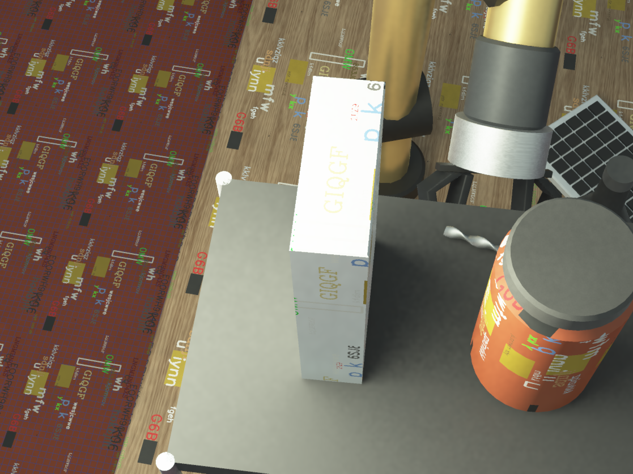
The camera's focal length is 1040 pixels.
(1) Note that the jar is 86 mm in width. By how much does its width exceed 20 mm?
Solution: 66 mm.
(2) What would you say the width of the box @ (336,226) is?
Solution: 45 mm.
